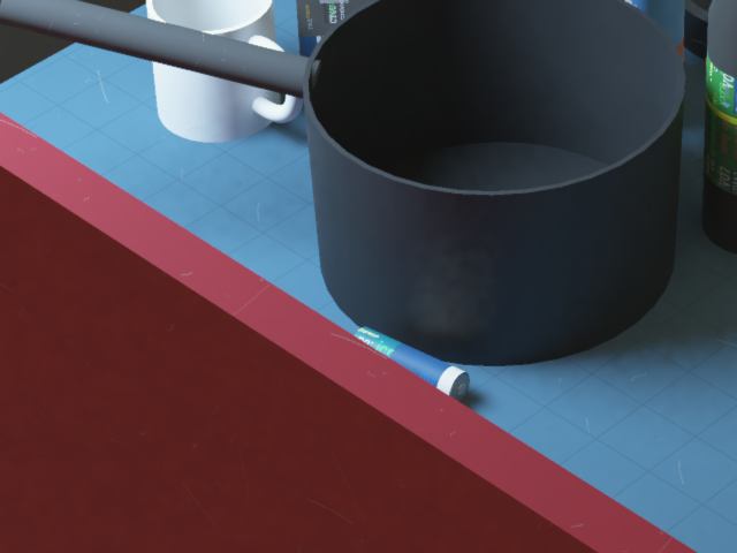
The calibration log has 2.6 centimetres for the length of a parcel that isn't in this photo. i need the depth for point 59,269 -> 108.7 centimetres
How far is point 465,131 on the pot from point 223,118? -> 13.8 centimetres
